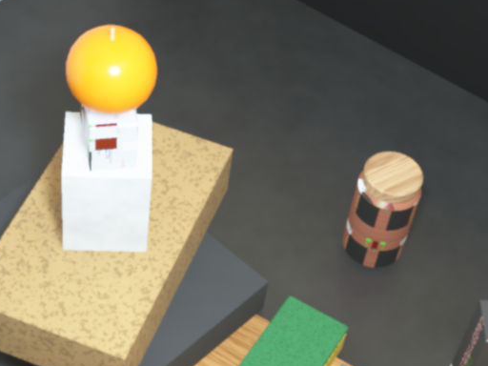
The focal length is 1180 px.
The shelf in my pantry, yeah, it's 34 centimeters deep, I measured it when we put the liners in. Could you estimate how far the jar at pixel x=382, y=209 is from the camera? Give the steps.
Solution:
True span ≈ 6.0 cm
Endpoints: (352, 199), (412, 219)
Apparent span = √((412 - 352)² + (219 - 199)²) = 63 px
Depth = focal length × true span / apparent span = 1180 × 6.0 / 63 = 112.4 cm
